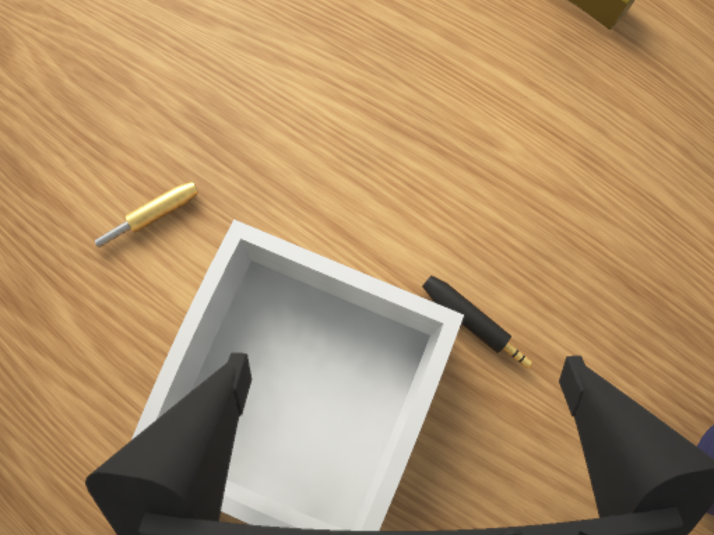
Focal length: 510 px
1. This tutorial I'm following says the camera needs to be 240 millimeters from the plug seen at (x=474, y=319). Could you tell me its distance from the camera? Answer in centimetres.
~19.4 centimeters
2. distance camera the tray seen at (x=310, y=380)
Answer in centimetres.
~19 centimeters
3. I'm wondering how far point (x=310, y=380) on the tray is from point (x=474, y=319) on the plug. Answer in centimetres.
~6.7 centimeters
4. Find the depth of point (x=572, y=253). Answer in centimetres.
~21.3 centimeters
